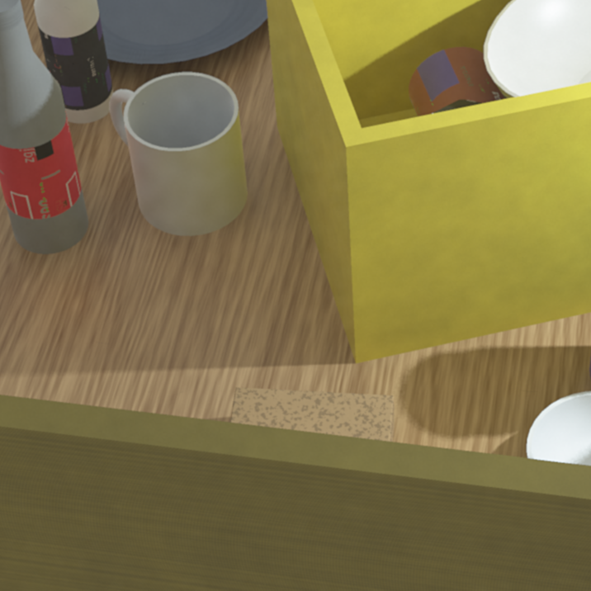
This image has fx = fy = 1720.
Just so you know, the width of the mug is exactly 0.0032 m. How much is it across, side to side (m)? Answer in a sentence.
0.0032 m can't be right. It looks like about 0.09 m.
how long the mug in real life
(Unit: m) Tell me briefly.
Somewhere around 0.13 m.
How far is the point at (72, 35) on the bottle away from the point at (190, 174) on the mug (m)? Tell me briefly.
Somewhere around 0.17 m.
